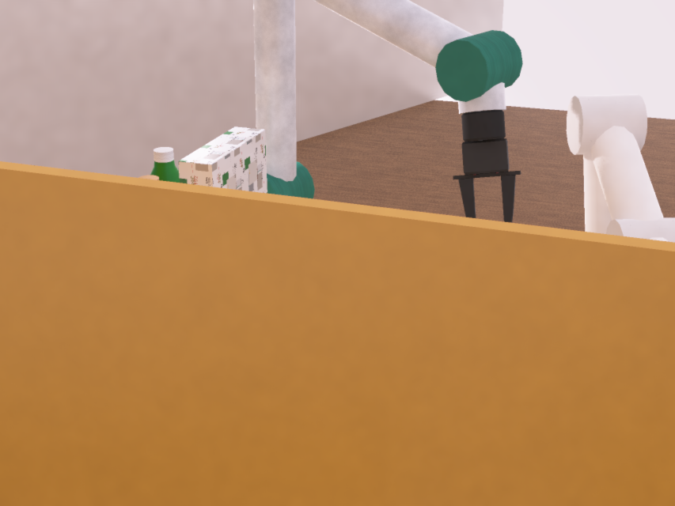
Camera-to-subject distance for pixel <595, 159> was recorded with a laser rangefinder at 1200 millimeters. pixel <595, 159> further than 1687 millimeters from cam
No.

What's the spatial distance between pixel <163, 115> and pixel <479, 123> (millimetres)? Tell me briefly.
Straight line: 2667 millimeters.

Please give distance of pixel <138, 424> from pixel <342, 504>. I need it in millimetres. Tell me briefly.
Straight line: 187 millimeters.

